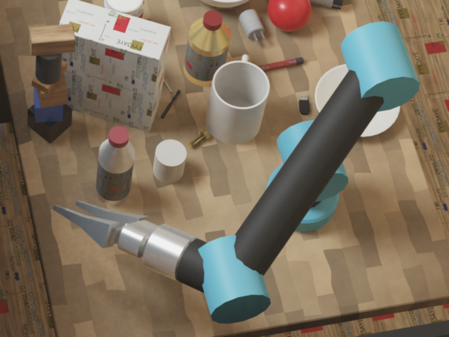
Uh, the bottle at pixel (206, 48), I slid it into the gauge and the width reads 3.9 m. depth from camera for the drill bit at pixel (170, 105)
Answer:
around 2.68 m
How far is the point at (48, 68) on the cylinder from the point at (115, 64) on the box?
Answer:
around 0.11 m
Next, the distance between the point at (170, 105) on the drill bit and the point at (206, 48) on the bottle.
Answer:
around 0.12 m
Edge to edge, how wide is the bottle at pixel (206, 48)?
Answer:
3.9 m can't be right. It looks like about 0.07 m.
